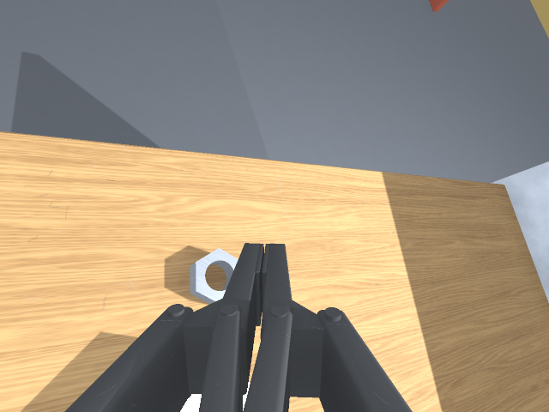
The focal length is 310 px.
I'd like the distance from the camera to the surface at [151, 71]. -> 112.7 centimeters
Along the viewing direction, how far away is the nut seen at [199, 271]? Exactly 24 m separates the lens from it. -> It looks closer to 24.4 centimeters, so I'd double-check that 24 m.
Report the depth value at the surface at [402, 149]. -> 166.7 centimeters
